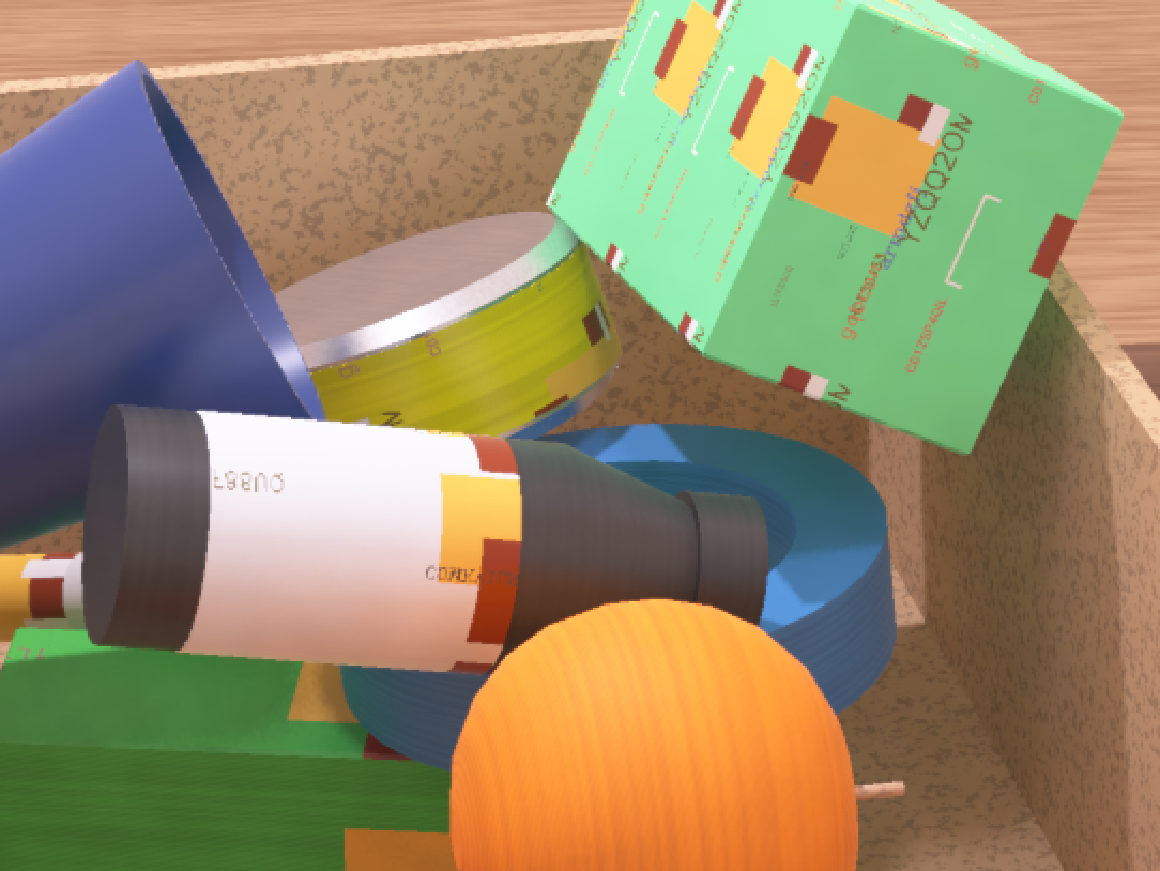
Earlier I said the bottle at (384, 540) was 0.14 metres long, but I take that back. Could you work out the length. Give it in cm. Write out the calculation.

Depth ≈ 89.9 cm
Edges: (84, 522), (766, 579)
Size in pixels = √((766 − 84)² + (579 − 522)²) = 684 px
Focal length ≈ 4890 px
Real size = depth × size in pixels ÷ focal length = 89.9 × 684 ÷ 4890 = 12.6 cm
